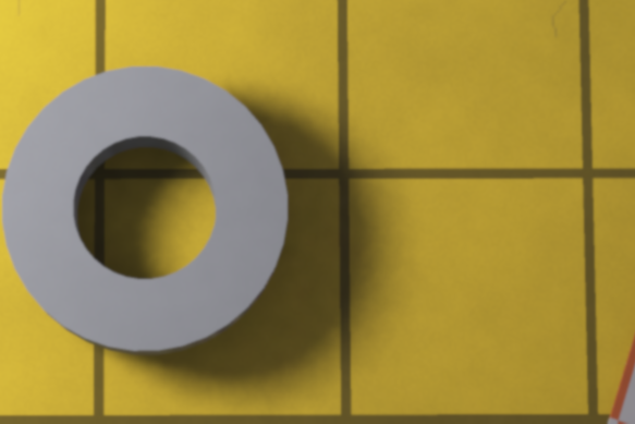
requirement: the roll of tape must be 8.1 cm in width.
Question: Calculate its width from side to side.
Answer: 6.3 cm

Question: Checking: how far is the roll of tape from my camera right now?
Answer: 58.7 cm

